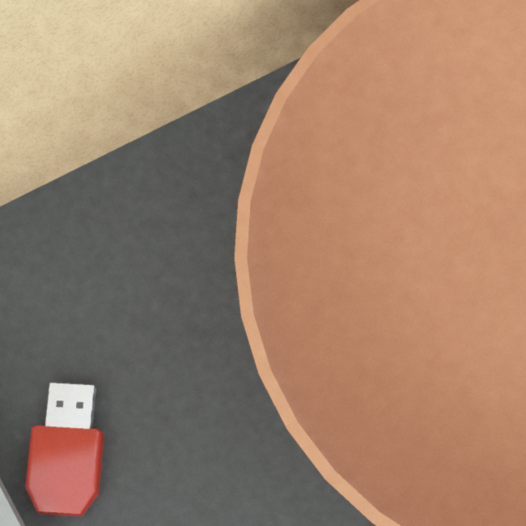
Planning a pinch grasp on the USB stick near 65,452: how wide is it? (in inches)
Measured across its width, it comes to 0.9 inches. From what you told me, 0.9 inches.
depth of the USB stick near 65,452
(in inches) The depth is 22.8 inches.
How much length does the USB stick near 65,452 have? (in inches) 1.6 inches end to end.
